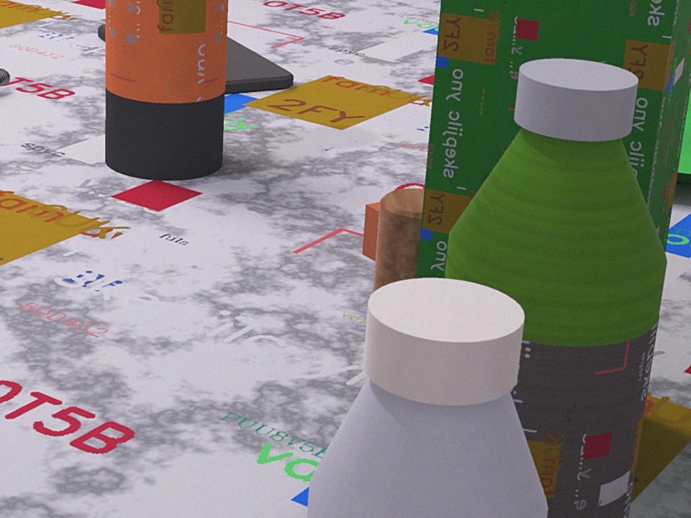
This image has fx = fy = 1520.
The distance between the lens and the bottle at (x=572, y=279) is 14.8 inches.
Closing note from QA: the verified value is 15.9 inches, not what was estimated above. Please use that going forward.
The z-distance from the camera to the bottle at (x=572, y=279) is 15.9 inches.
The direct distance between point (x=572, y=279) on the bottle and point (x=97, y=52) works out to 27.5 inches.
